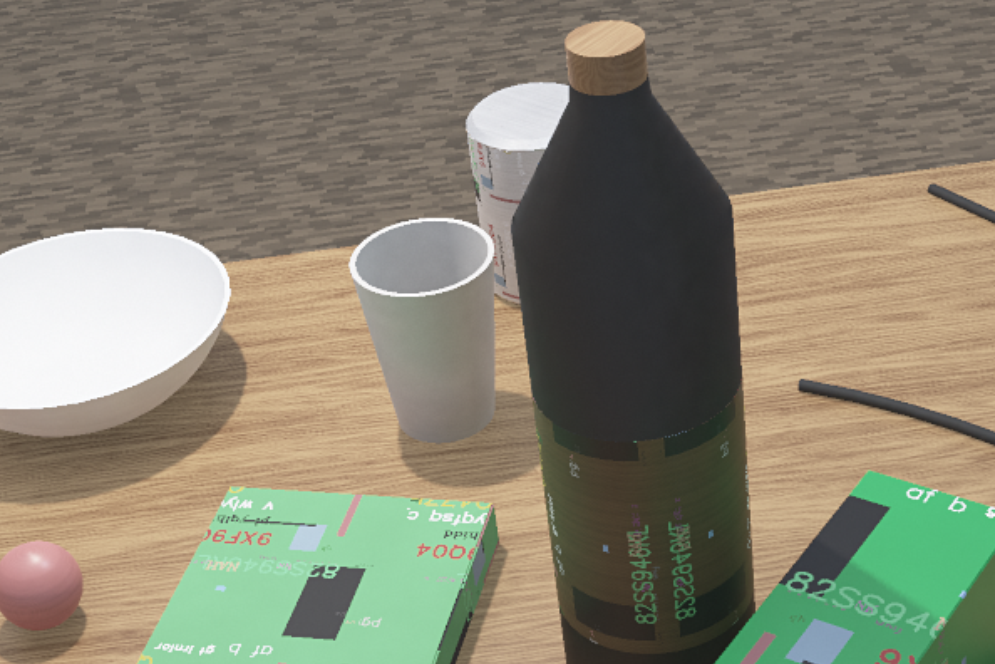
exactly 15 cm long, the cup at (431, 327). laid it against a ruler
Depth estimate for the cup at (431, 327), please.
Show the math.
True span ≈ 15.0 cm (given)
Endpoints: (422, 218), (422, 440)
Span in pixels = 440 − 218 = 222 px
Focal length ≈ 2120 px
Depth = focal length × true span ÷ span in pixels = 2120 × 15.0 ÷ 222 = 143.2 cm
